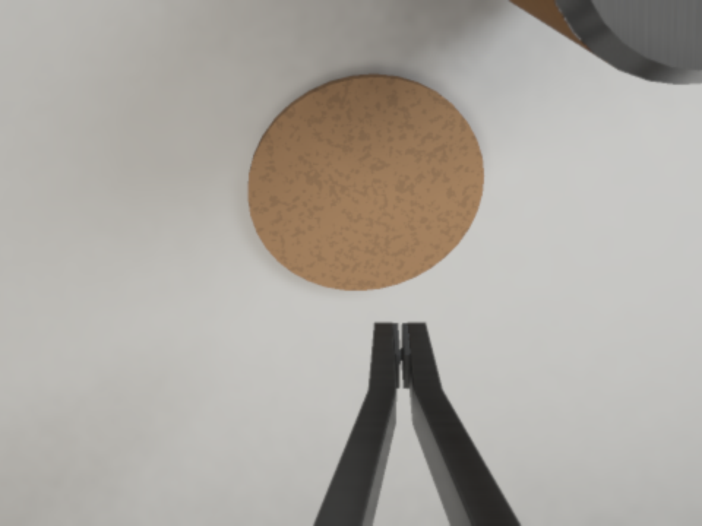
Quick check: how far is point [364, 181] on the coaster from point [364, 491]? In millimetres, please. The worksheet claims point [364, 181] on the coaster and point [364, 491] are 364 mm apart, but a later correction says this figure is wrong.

roughly 132 mm

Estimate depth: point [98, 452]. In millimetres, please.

roughly 308 mm

